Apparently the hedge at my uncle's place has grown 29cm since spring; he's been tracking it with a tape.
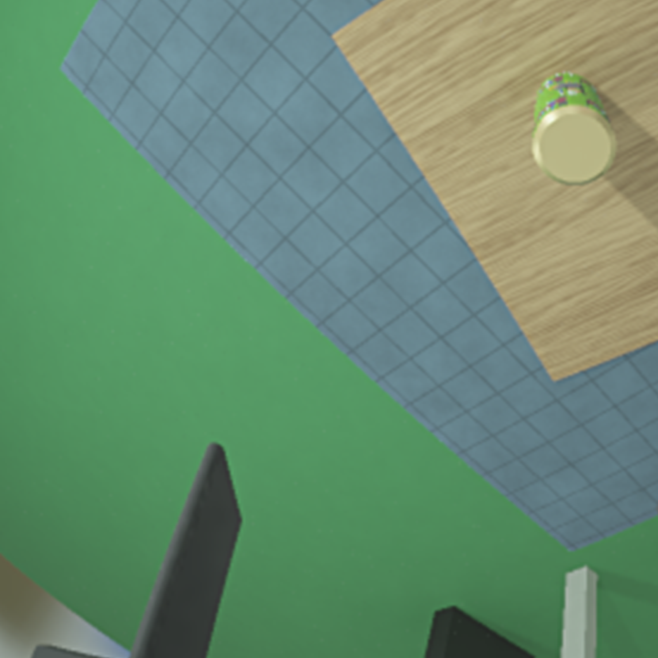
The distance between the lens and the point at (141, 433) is 211cm.
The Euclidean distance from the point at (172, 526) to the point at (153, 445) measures 52.1cm.
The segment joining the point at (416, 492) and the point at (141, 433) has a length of 101cm.
